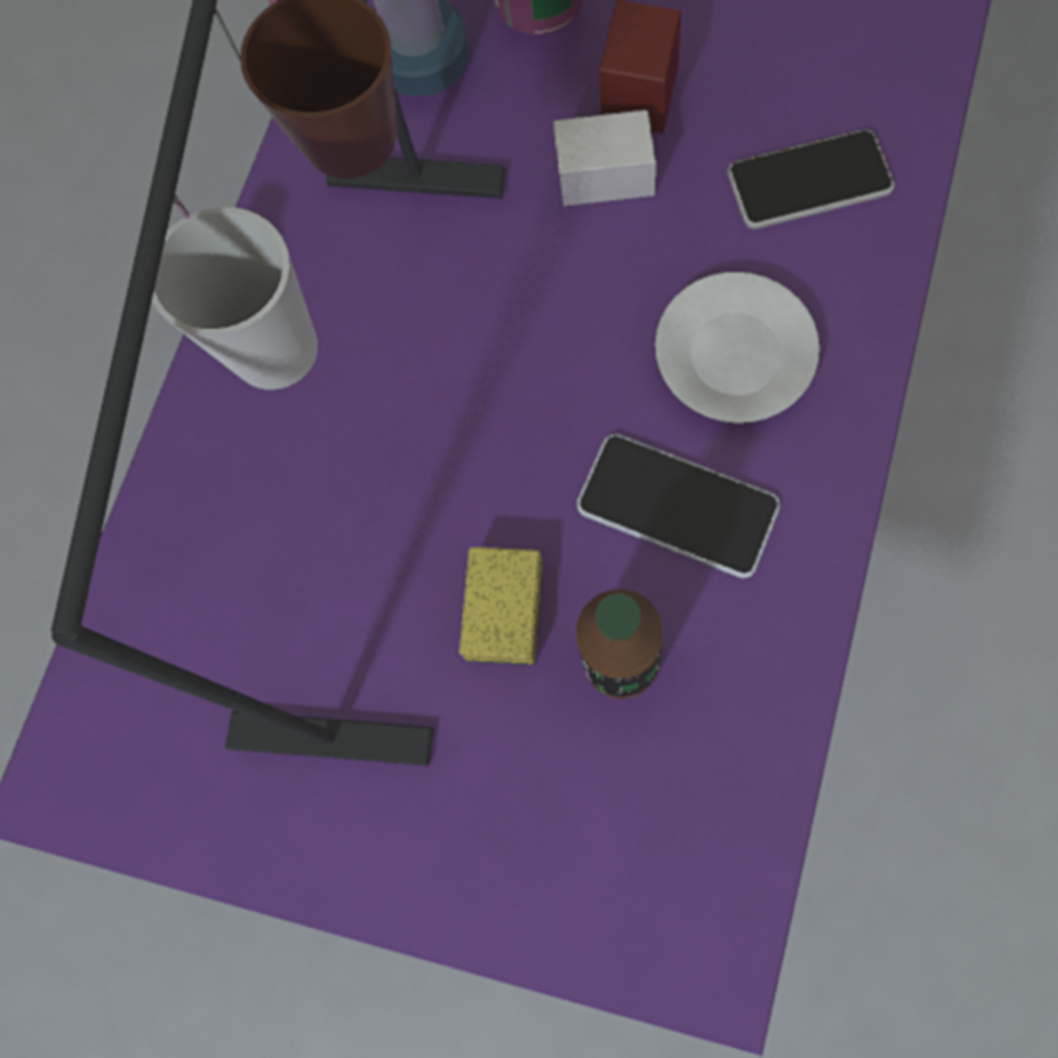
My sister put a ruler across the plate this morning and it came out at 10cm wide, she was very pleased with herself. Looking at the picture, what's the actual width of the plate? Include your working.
True size ≈ 10.0 cm (from the question)
No estimate is needed, so the answer is 10.0 cm.
